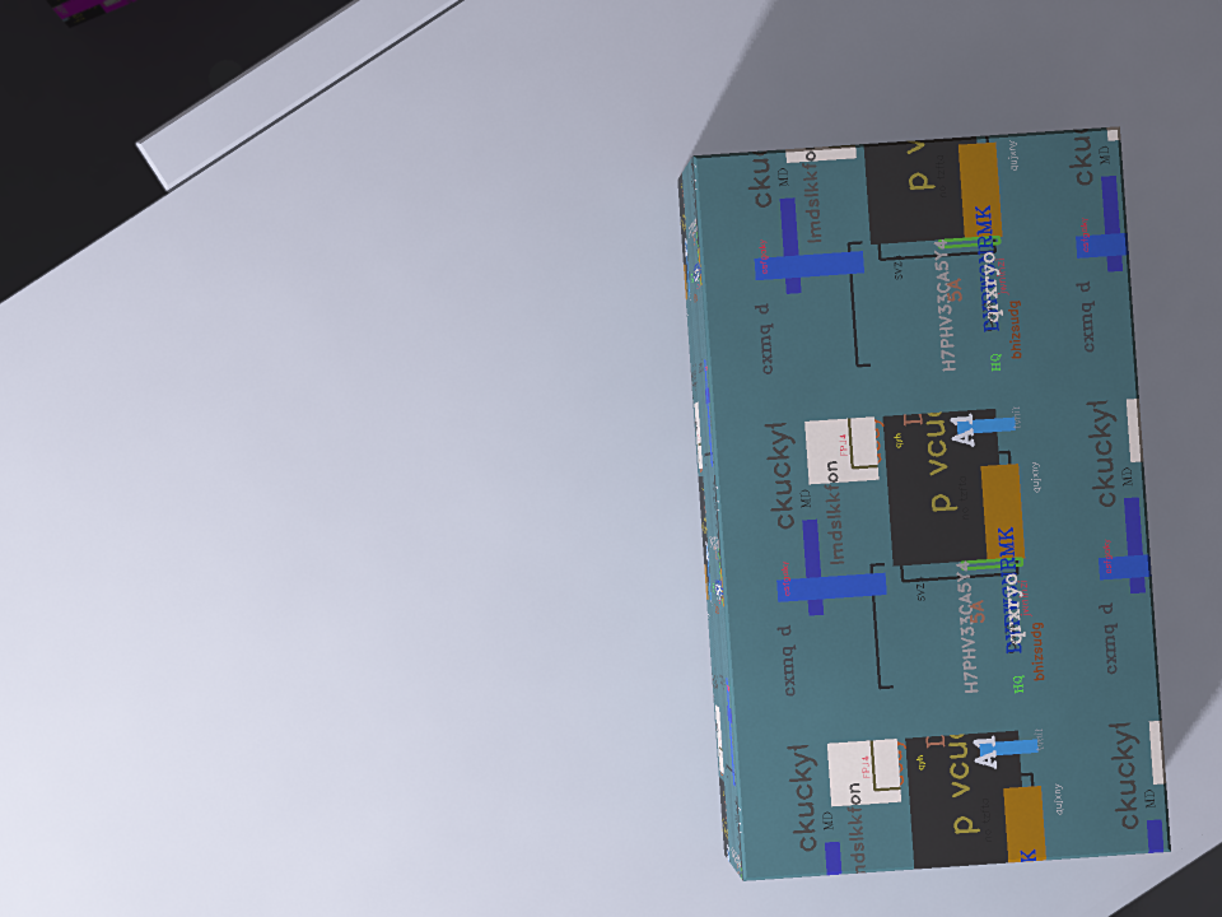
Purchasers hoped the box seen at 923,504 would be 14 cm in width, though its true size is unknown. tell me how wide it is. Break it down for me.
Depth ≈ 84.8 cm
Endpoints: (702, 519), (1145, 488)
Apparent span = √((1145 − 702)² + (519 − 488)²) = 444 px
Focal length ≈ 3700 px
Real span = depth × apparent span / focal length = 84.8 × 444 / 3700 = 10.2 cm
